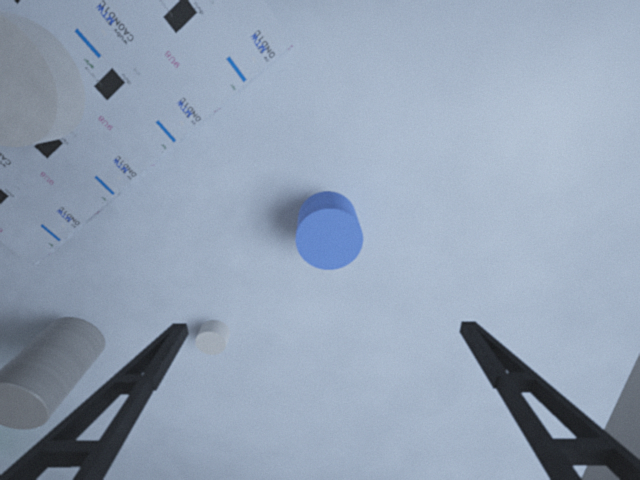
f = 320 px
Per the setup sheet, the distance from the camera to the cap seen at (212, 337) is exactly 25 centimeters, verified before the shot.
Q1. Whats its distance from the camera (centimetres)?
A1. 25 centimeters

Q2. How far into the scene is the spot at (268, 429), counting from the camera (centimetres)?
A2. 31.9 centimeters

